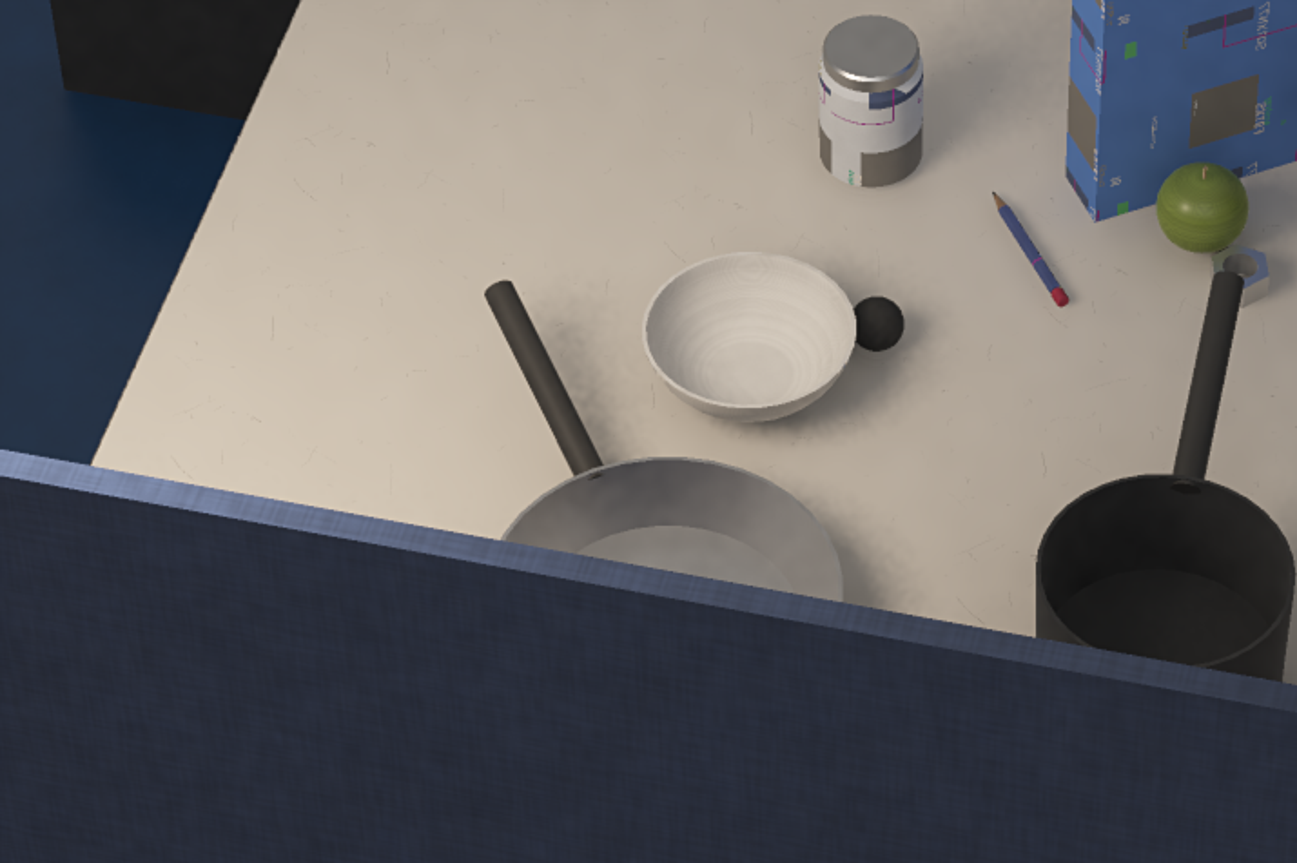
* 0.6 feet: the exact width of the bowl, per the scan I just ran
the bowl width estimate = 0.6 feet
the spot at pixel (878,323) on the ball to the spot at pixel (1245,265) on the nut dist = 1.1 feet
